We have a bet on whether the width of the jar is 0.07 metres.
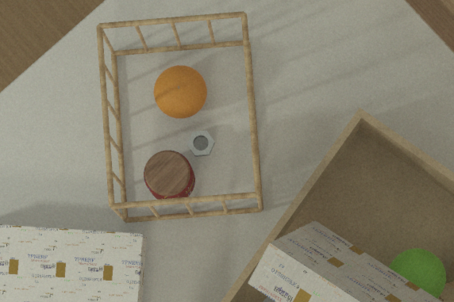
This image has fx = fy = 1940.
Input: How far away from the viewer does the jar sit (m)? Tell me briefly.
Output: Roughly 2.5 metres from the viewpoint.
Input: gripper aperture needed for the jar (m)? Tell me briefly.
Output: roughly 0.06 metres
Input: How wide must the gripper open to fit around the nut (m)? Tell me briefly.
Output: 0.03 metres or so.
